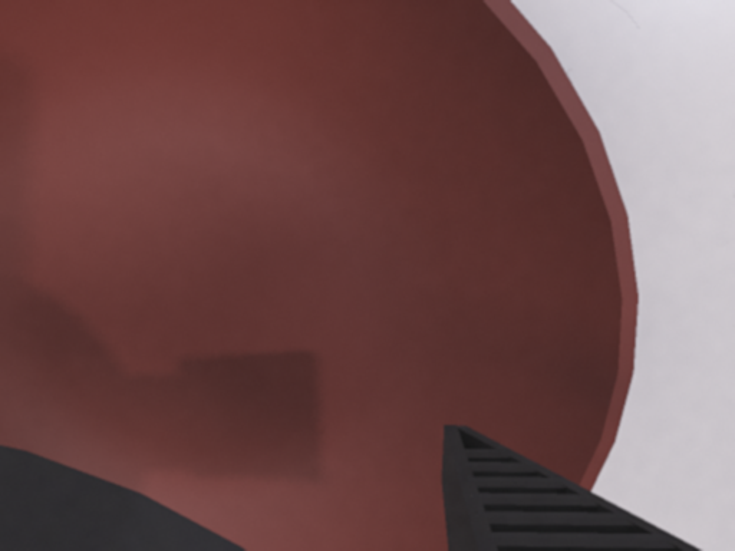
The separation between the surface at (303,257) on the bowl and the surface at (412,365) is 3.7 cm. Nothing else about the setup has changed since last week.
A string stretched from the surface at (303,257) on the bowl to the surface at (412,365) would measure 3.7 cm.
